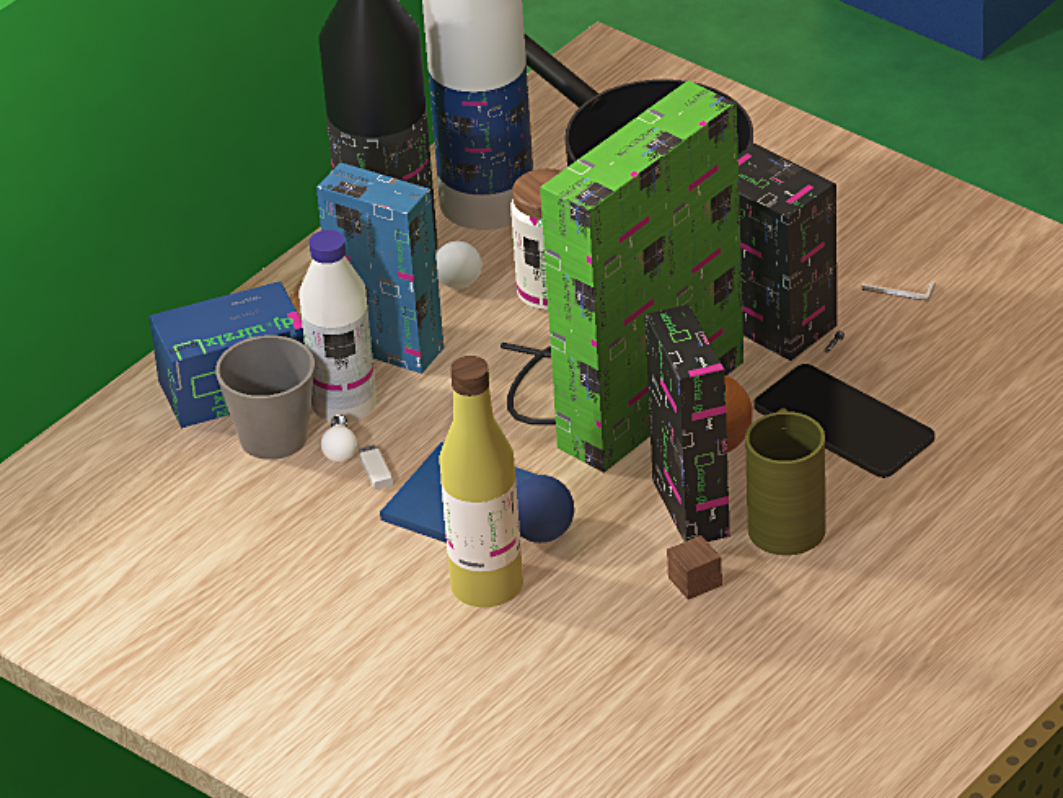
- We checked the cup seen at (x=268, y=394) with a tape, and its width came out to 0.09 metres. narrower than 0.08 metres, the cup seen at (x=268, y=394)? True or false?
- False
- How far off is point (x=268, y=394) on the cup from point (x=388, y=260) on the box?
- About 0.2 metres
